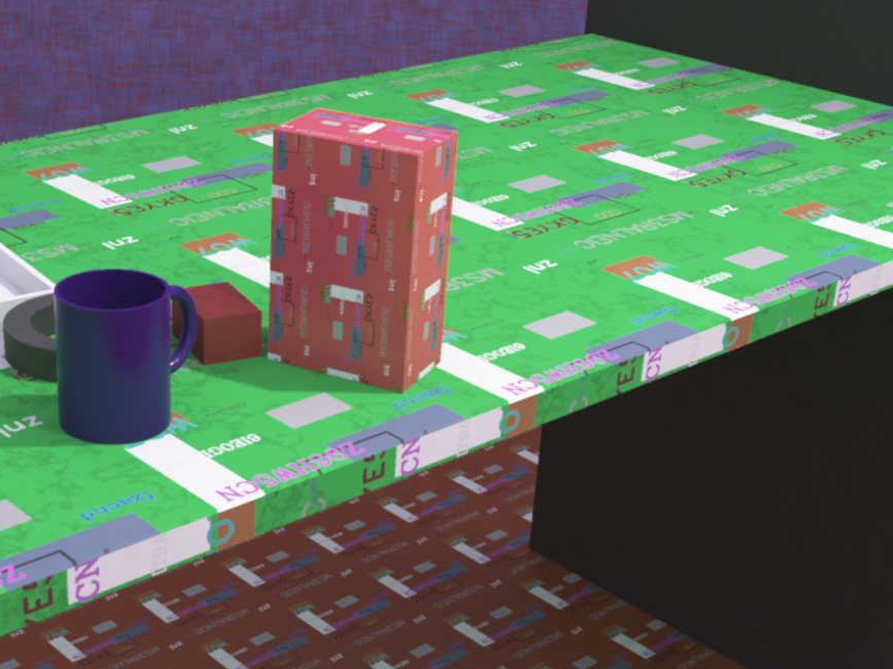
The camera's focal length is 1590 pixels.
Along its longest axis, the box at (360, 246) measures 17.9 centimetres.
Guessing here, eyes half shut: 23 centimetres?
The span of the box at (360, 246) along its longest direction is 17.9 centimetres.
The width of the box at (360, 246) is 12.2 centimetres.
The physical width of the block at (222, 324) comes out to 4.6 centimetres.
